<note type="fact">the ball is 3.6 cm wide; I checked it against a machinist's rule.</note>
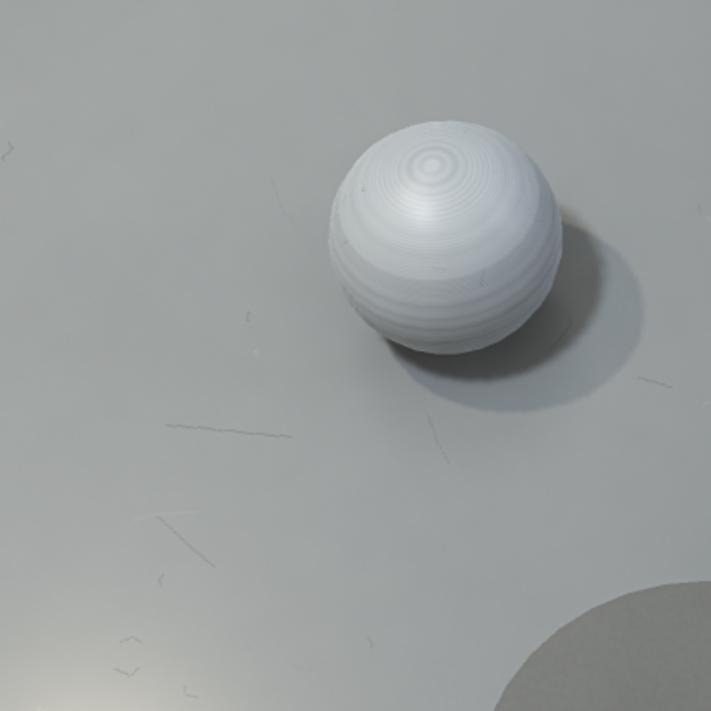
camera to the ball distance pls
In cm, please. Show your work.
Actual size ≈ 3.6 cm, as given
Edge pixels: (328, 238), (561, 238)
Apparent size = 561 − 328 = 233 px
Focal length ≈ 2070 px
Depth = focal length × actual size ÷ apparent size = 2070 × 3.6 ÷ 233 = 32.0 cm
